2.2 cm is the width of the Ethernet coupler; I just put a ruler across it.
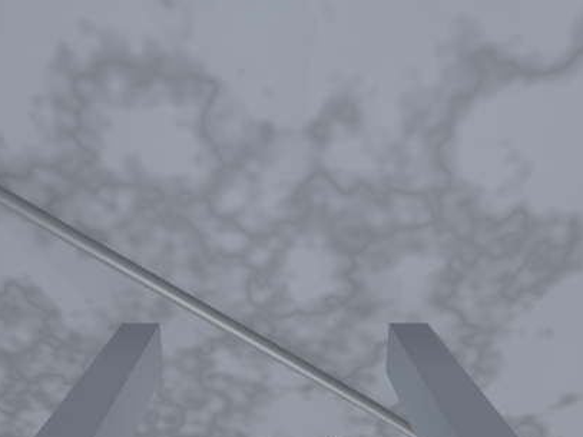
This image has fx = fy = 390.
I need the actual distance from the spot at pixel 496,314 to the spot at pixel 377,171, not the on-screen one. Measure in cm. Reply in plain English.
Close to 7.8 cm.

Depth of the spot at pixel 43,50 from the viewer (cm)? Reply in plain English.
The spot at pixel 43,50 sits about 11.3 cm away.

